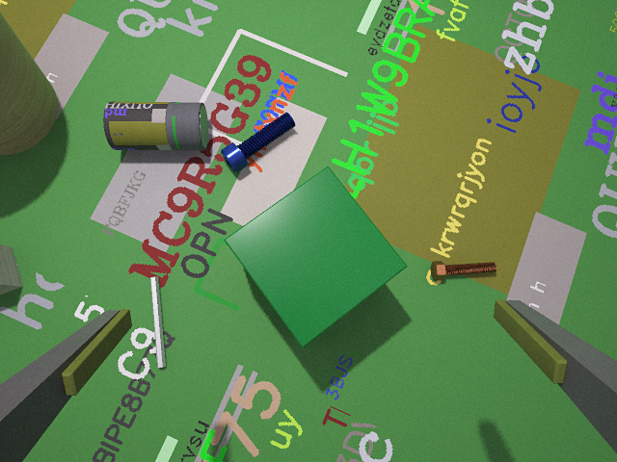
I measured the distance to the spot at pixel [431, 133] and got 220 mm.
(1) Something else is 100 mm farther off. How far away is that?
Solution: Going by the figure you gave, it's 320 mm.
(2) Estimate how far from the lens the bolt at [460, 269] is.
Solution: The depth is 201 mm.
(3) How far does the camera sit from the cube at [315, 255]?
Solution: 156 mm.
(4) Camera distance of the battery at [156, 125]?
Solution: 193 mm from the camera.
